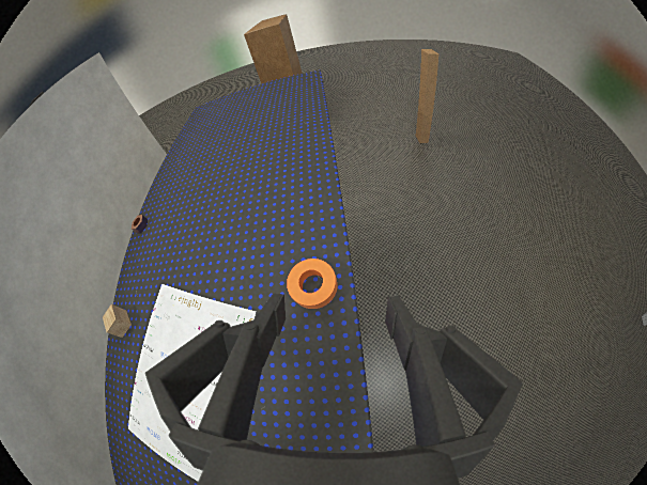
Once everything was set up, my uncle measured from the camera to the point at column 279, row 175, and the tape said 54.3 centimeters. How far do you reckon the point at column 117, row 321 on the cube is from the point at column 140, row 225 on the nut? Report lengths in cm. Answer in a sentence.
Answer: It comes to 28.4 centimeters.
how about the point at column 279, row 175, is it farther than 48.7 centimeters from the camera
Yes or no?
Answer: yes
